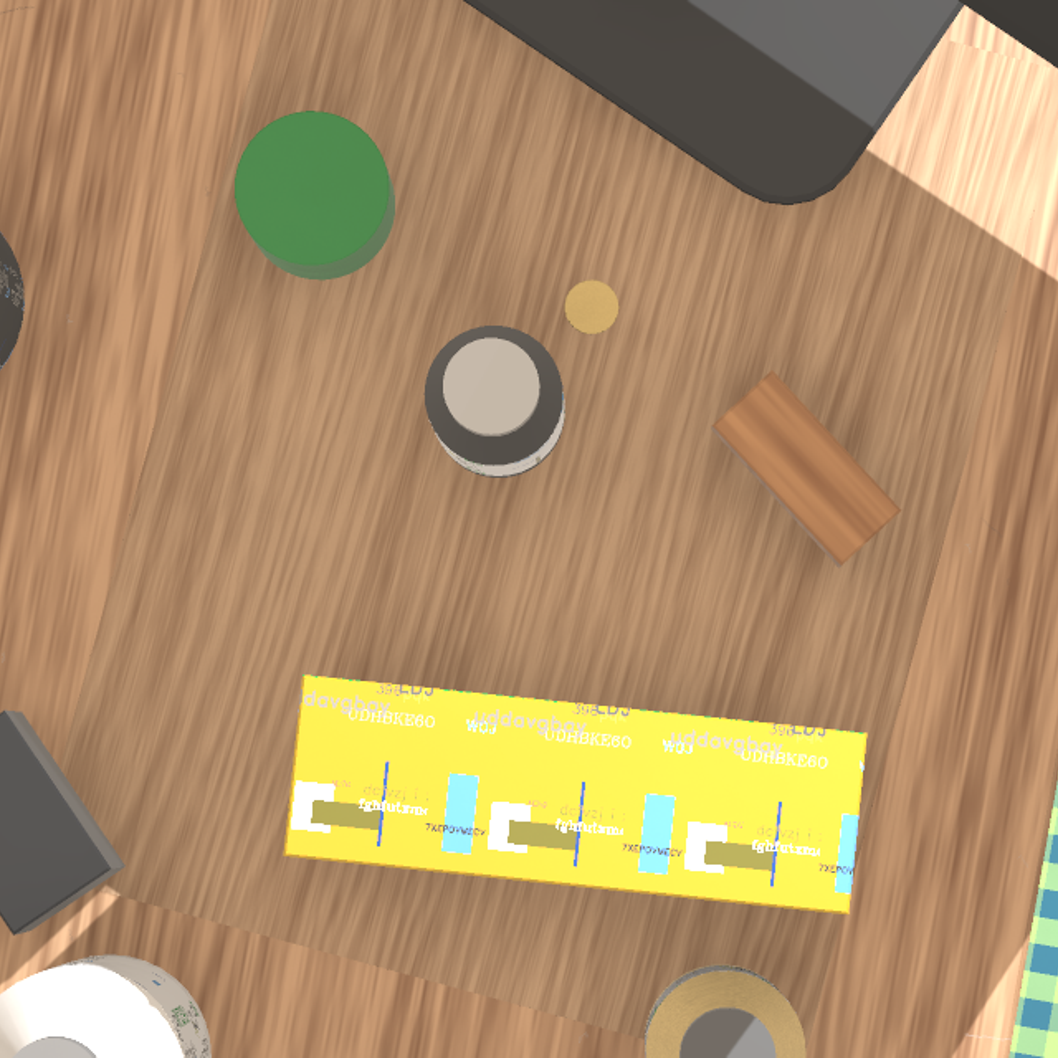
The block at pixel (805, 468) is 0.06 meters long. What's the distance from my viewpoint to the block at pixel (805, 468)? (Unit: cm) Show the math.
Actual size: about 6.0 cm (given)
Edges: (740, 398), (869, 538)
Size in pixels = sqrt((869 - 740)^2 + (538 - 398)^2) = 190 px
Focal length: about 5960 px
Depth = focal length * actual size / size in pixels = 5960 * 6.0 / 190 = 188.2 cm
